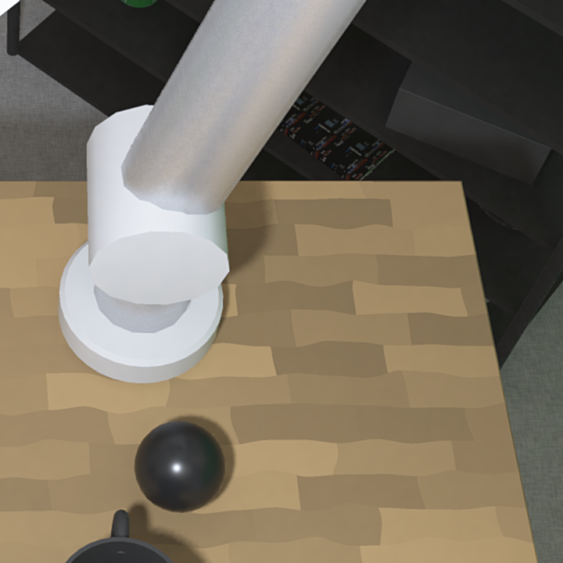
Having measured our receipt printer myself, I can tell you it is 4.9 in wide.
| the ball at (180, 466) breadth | 2.6 in. |
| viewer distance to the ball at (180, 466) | 42 in. |
